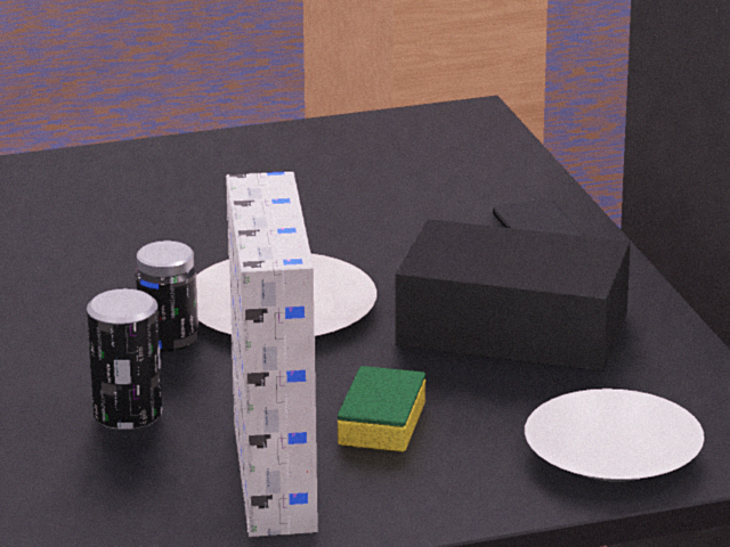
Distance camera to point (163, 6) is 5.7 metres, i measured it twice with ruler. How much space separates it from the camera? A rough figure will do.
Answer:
5.7 metres
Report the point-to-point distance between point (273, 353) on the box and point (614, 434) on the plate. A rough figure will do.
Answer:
roughly 0.4 metres
